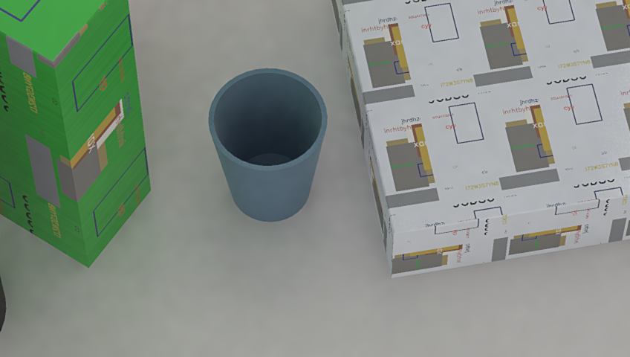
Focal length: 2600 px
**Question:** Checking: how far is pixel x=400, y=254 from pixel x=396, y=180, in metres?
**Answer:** 0.04m

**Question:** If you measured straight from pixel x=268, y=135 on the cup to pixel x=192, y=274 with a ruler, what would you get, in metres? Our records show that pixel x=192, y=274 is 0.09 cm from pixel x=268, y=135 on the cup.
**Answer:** About 0.09m, going by the photo. Is 0.09 cm a typo?

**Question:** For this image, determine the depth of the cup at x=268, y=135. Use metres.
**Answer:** 1.49m

